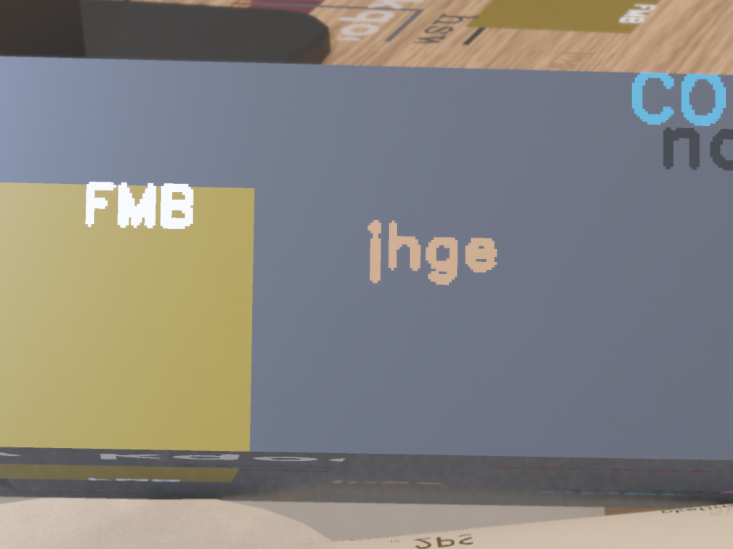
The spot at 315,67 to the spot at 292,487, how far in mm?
roughly 119 millimetres
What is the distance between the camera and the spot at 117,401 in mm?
roughly 482 millimetres
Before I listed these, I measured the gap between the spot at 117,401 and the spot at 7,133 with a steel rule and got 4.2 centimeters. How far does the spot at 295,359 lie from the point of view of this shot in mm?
roughly 484 millimetres
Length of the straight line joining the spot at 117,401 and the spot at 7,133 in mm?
42 millimetres
